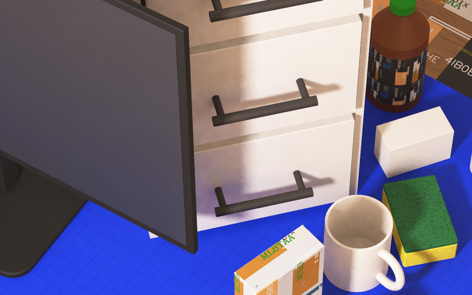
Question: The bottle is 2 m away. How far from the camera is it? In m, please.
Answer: 2 m

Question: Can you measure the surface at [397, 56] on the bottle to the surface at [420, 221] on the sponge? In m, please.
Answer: 0.19 m

